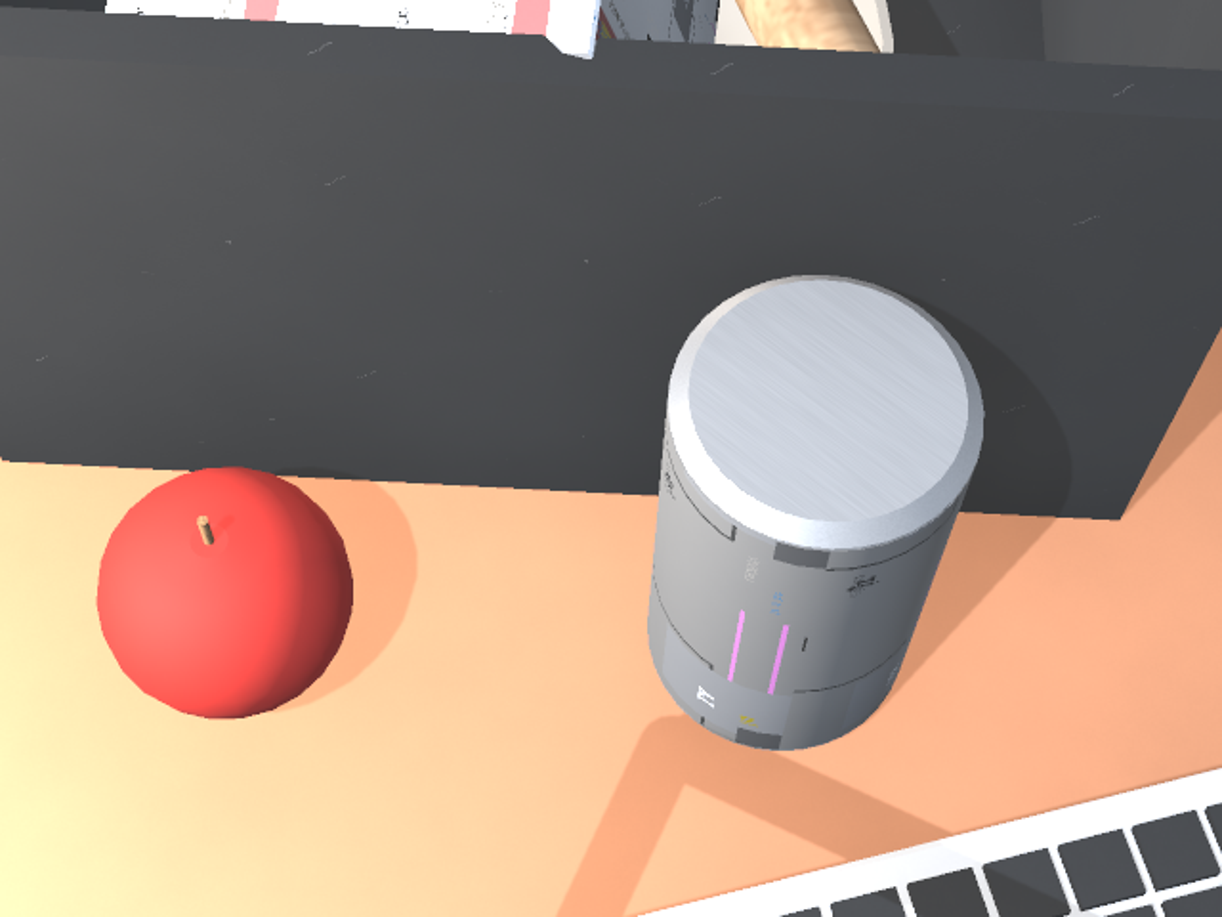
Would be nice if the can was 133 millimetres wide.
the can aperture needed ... 63 millimetres
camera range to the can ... 413 millimetres
